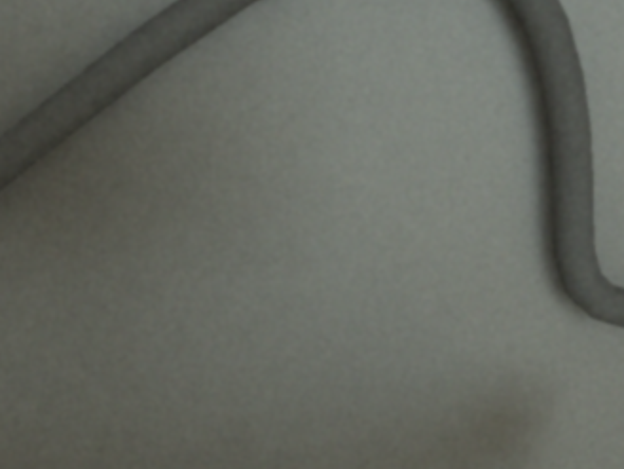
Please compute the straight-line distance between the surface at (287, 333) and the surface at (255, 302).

0.3 in

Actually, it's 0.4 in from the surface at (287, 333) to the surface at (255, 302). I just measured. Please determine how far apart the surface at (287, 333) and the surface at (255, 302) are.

0.4 in

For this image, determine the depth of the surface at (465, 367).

7.1 in

